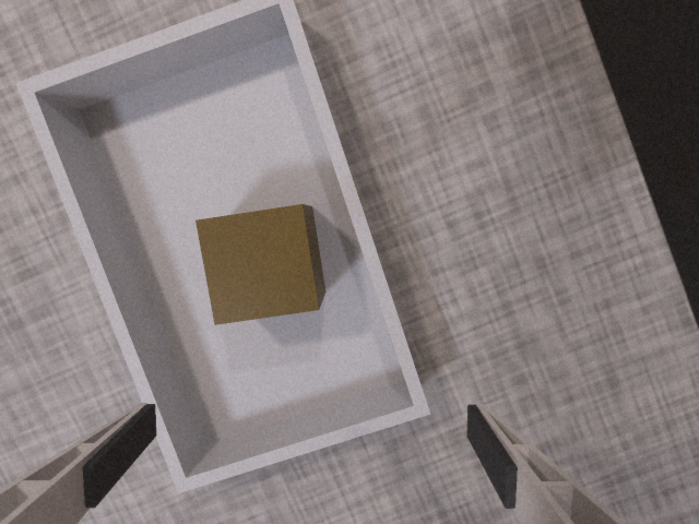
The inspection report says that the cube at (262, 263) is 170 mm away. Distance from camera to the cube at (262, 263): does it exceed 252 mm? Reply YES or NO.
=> NO.
